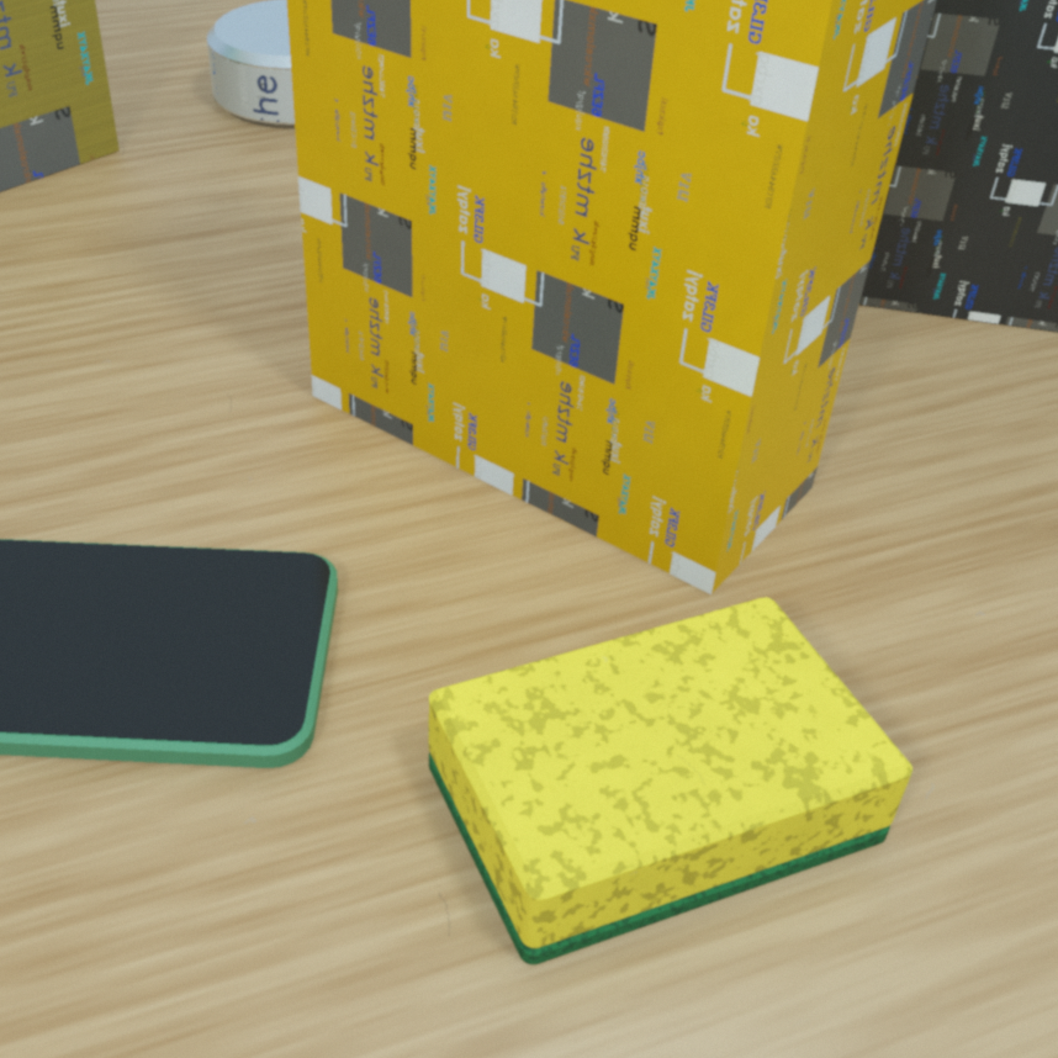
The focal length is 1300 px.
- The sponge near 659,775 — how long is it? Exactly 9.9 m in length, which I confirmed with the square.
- I think there's been a mix-up: it looks like 9.9 cm, not 9.9 m.
